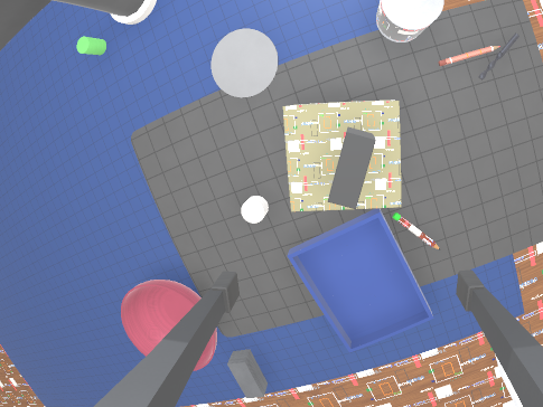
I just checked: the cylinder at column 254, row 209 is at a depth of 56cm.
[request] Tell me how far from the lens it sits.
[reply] 56cm
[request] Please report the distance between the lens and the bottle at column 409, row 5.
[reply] 32.5cm
